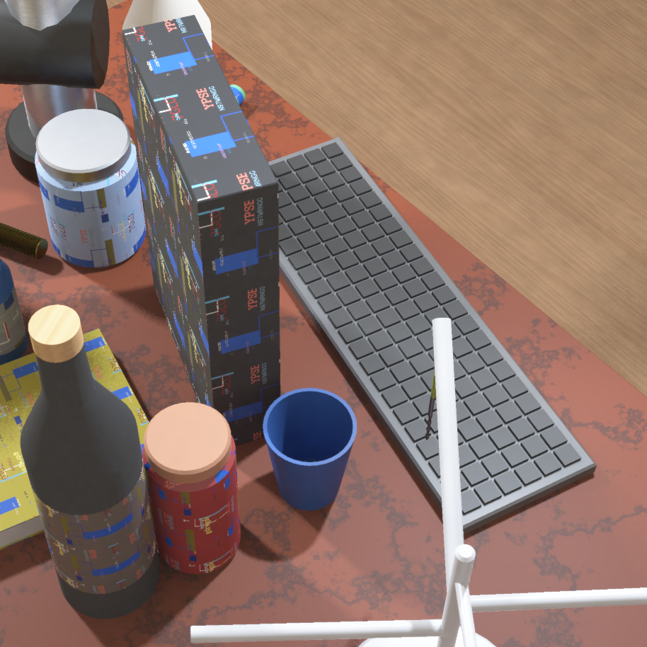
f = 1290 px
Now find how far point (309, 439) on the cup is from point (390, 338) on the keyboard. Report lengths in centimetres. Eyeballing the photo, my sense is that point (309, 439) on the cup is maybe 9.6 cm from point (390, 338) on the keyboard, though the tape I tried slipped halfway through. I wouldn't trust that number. 13.4 cm
